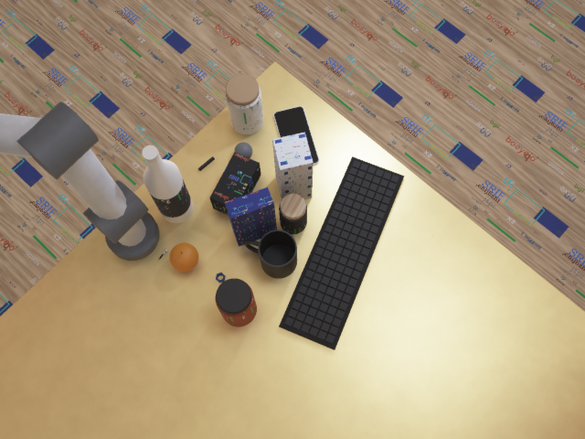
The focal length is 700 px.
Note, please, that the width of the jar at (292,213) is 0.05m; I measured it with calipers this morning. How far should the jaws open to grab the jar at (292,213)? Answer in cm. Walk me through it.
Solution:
Real size = 5.0 cm (your figure)
There's nothing to calculate: the width is 5.0 cm.
